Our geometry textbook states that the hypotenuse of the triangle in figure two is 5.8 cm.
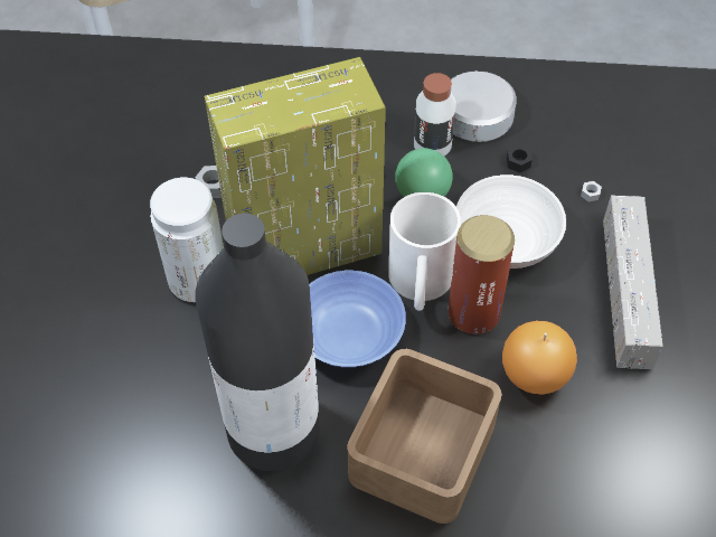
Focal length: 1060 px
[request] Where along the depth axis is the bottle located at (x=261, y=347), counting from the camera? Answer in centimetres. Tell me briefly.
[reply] I'd estimate 80 cm.
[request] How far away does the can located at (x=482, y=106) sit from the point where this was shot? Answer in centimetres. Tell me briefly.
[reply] Depth: 119.5 cm.
